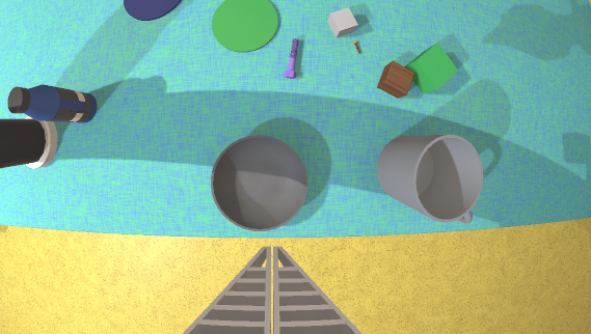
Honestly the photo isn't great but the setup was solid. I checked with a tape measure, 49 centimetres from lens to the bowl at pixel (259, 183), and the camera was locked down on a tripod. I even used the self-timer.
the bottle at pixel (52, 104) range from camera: 33.8 centimetres.
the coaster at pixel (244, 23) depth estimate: 46.6 centimetres.
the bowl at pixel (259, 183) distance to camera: 49 centimetres.
